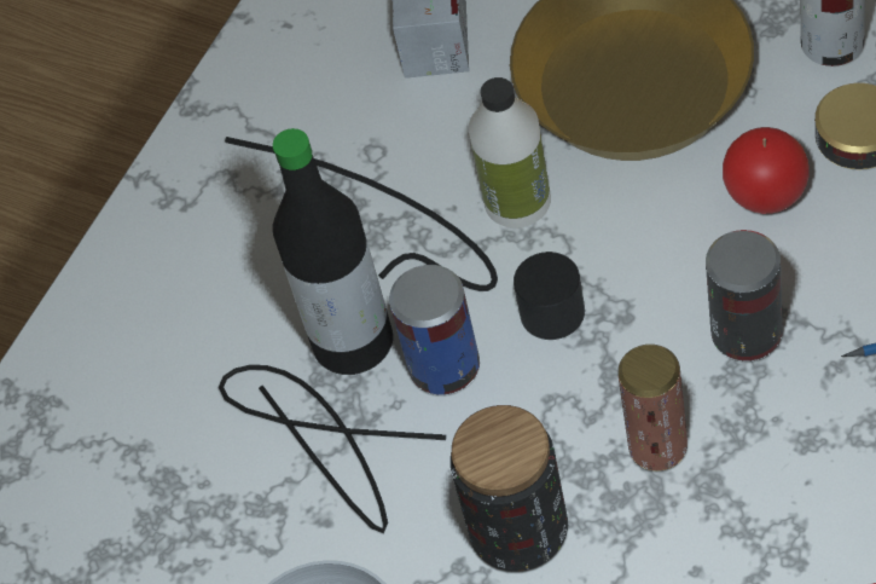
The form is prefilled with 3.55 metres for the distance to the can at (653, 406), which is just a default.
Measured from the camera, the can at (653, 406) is 1.97 metres away.
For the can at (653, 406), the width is 0.05 metres.
